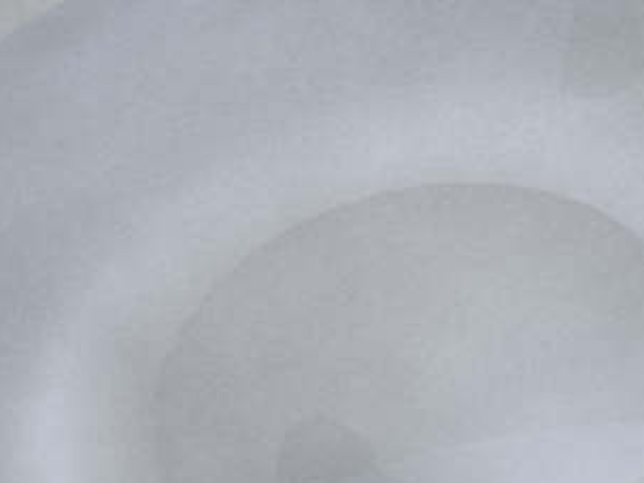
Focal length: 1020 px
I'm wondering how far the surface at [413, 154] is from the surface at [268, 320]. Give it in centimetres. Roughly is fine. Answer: 3 cm
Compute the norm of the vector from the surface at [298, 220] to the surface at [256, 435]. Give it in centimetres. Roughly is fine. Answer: 3 cm
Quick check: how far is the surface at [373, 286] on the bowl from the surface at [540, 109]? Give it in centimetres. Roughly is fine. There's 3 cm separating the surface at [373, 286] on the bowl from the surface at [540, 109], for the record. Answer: 3 cm
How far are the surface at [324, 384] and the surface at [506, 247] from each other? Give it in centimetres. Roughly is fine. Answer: 3 cm
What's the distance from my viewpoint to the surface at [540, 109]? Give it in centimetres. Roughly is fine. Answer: 13 cm
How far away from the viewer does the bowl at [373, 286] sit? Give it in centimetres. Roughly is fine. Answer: 14 cm
